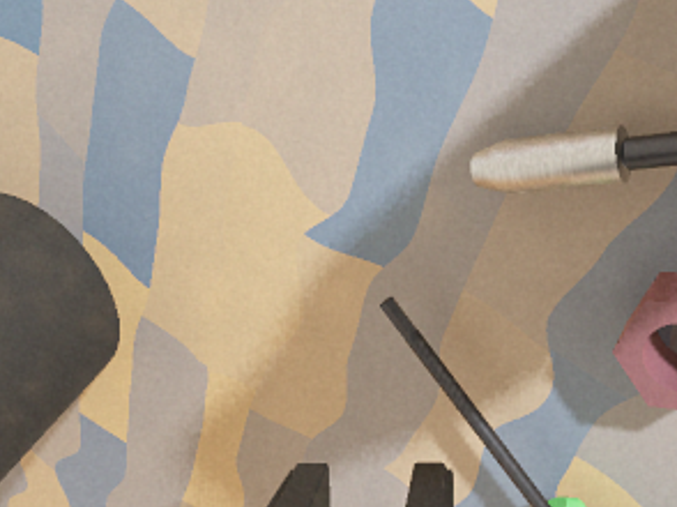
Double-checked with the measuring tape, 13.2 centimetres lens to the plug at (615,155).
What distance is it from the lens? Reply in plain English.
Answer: 13.2 centimetres, going by the figure you gave.
